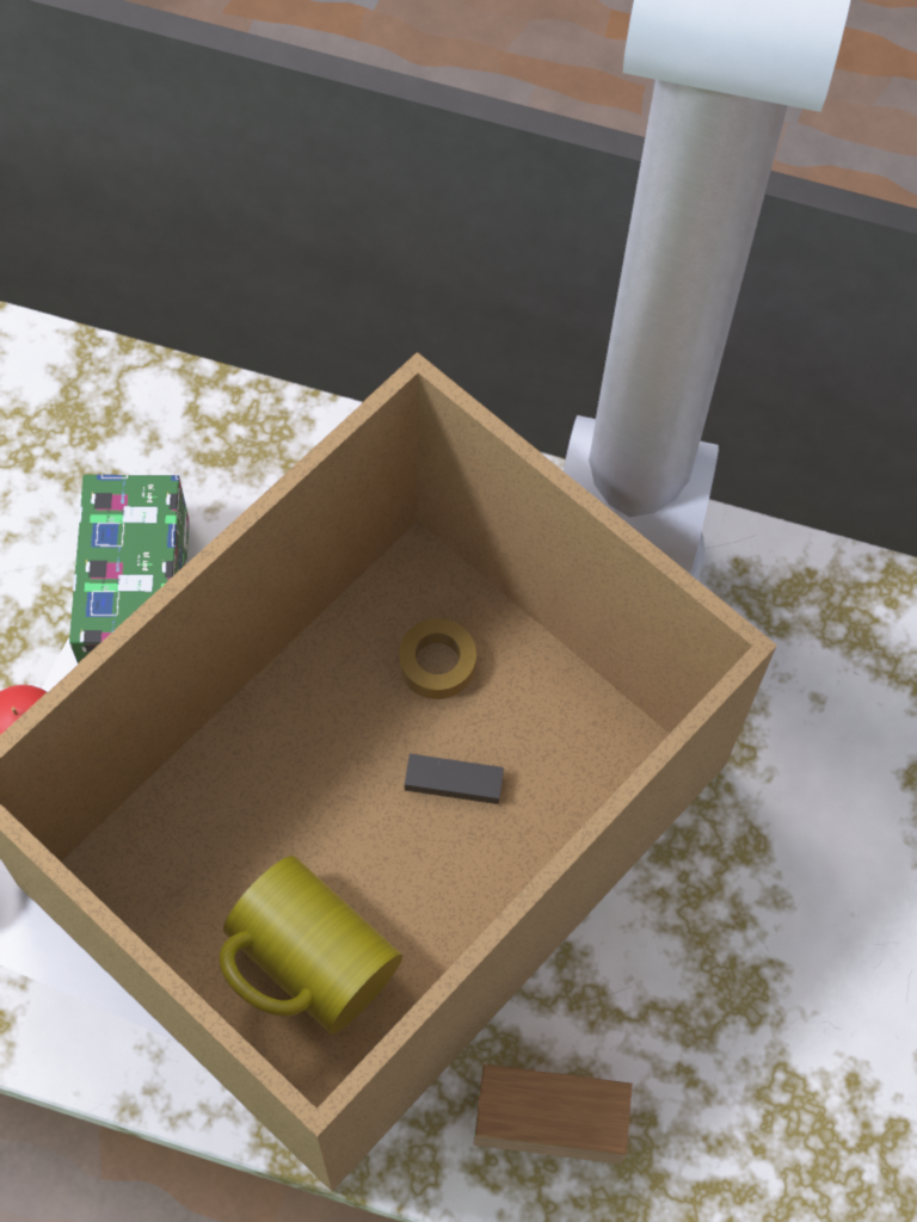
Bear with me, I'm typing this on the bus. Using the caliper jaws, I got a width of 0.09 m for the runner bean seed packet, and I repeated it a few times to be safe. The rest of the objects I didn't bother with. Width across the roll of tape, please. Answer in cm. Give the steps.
Distance from the camera ≈ 143.8 cm
Opposite edges: (399, 658), (475, 658)
Size in the image = 475 - 399 = 76 px
Focal length ≈ 2030 px
Actual size = distance from the camera × size in the image / focal length = 143.8 × 76 / 2030 = 5.4 cm
